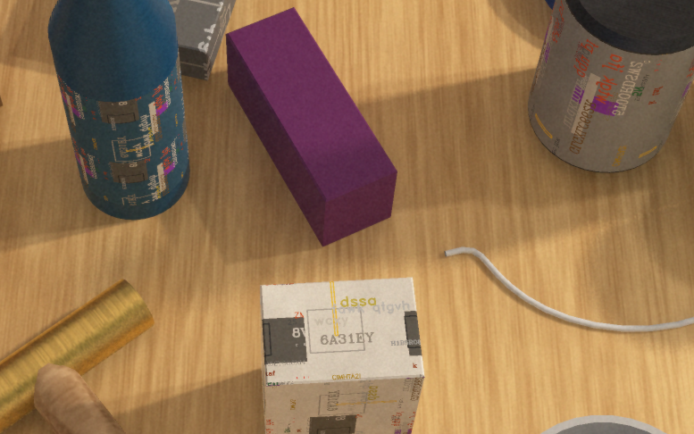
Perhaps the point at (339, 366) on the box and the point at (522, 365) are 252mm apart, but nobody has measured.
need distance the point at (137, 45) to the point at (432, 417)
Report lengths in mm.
about 219mm

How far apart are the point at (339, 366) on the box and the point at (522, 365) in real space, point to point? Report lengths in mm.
about 132mm

